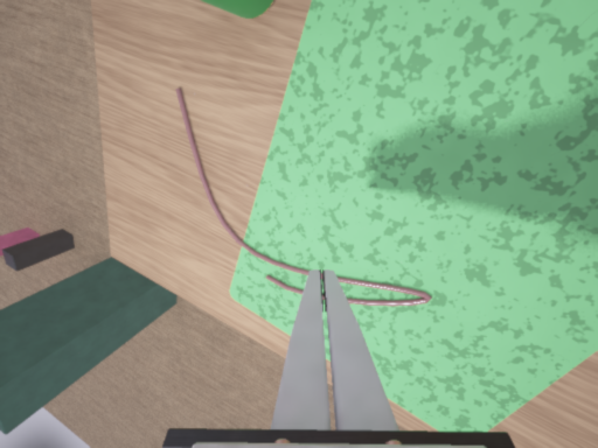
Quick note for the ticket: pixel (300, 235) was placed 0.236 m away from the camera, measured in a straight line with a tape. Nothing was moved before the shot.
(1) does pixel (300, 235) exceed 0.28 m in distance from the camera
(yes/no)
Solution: No.
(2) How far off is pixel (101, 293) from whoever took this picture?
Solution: 1.137 m.
